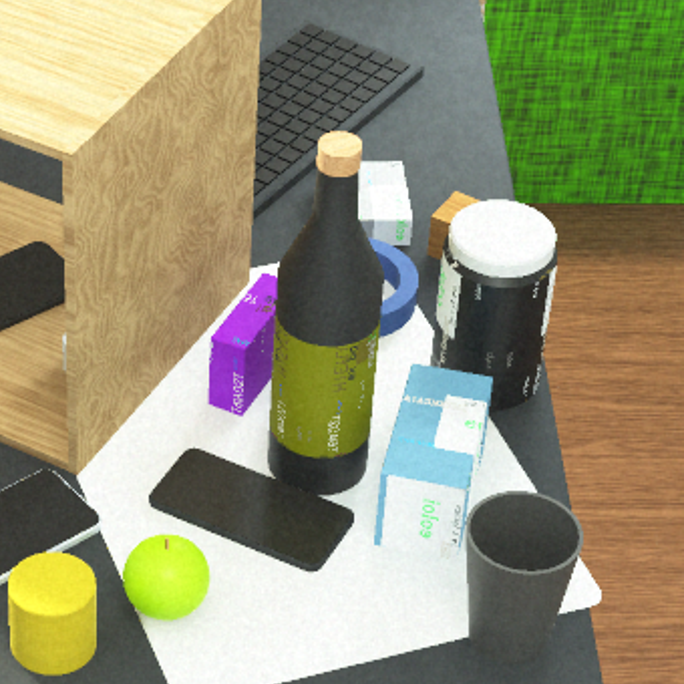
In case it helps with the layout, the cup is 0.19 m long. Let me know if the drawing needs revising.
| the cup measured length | 0.19 m |
